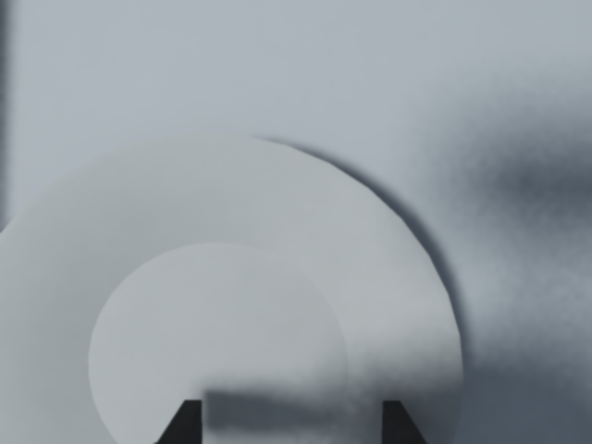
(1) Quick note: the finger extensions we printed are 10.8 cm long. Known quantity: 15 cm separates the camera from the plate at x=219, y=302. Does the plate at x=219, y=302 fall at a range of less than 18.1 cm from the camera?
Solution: yes
